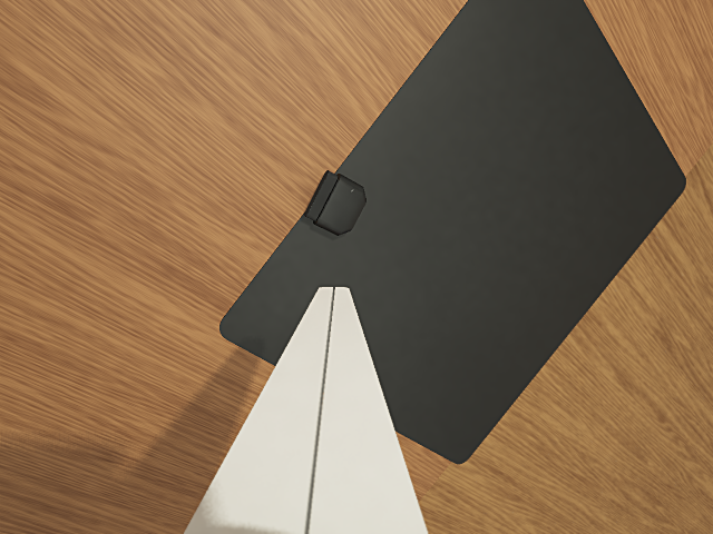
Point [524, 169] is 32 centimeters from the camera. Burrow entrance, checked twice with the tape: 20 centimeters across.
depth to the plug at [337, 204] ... 27 centimeters
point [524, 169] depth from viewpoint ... 32 centimeters
